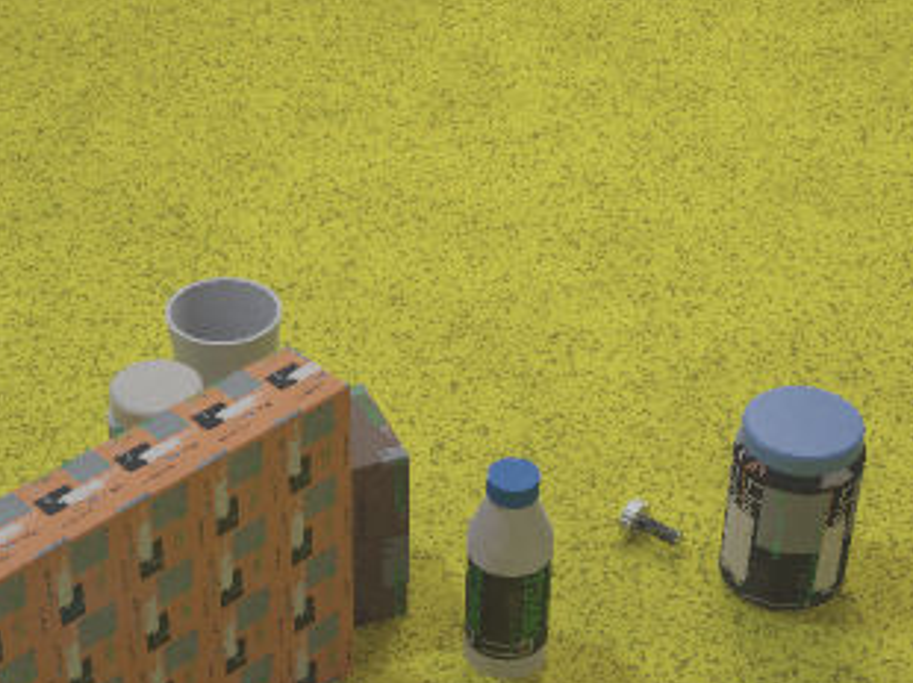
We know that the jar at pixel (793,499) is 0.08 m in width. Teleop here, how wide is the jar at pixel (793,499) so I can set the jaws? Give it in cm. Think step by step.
Physical size = 8.0 cm (from the question)
There's nothing to calculate: the width is 8.0 cm.
